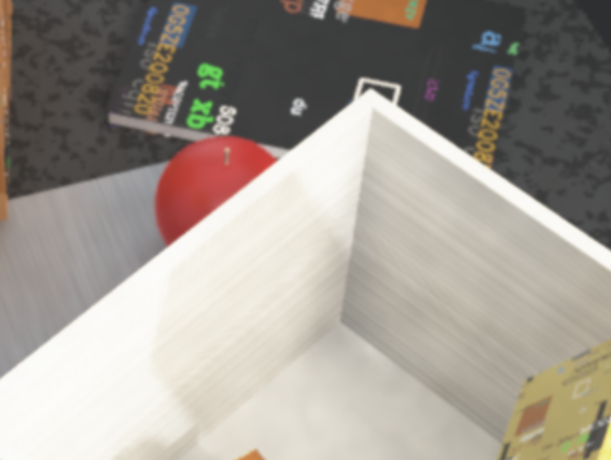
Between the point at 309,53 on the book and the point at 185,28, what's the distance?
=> ~76 mm
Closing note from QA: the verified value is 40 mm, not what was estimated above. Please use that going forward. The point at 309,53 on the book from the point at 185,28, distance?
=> I get 40 mm.
